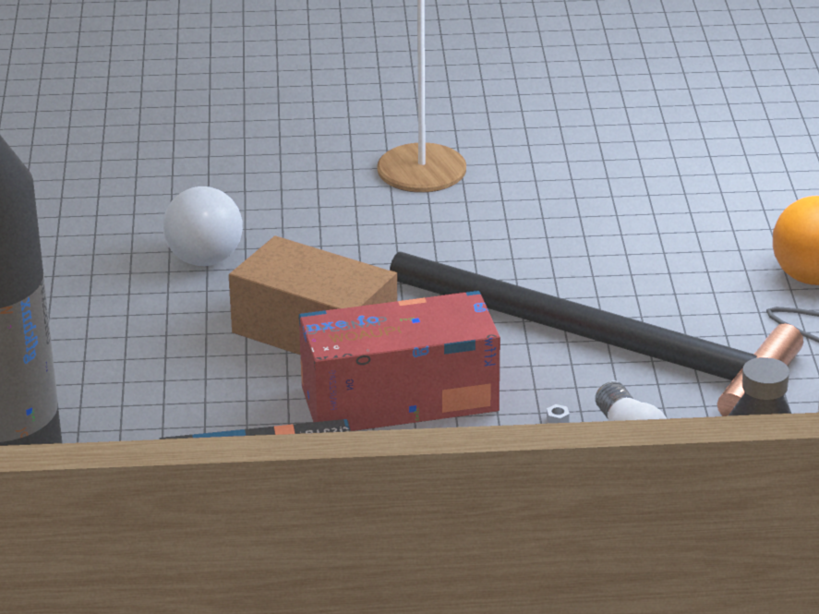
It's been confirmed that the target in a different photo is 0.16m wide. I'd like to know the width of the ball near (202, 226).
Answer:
roughly 0.07m
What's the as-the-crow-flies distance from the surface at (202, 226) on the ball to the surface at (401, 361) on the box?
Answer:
roughly 0.27m
